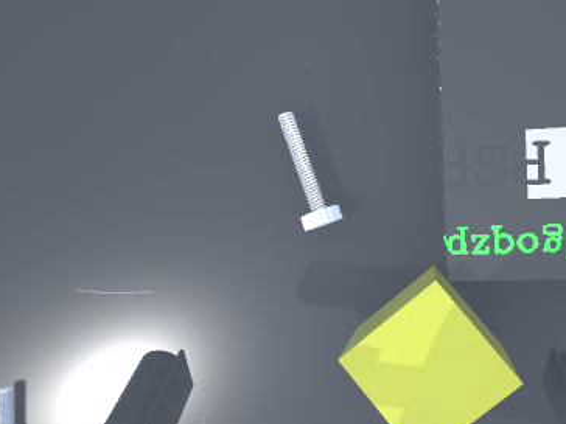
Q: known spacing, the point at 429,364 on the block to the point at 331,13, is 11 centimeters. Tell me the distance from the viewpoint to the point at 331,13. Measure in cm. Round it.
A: 14
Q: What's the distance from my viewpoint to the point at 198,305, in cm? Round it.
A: 16
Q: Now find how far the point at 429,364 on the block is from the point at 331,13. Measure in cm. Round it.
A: 11
